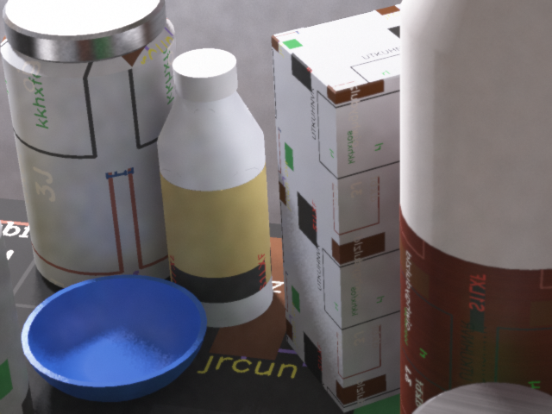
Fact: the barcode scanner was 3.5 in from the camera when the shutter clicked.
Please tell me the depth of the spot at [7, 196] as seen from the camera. 43.6 in
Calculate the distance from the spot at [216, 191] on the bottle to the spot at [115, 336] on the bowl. 3.7 in
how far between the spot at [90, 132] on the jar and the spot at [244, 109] 3 in
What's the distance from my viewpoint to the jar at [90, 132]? 28.1 in
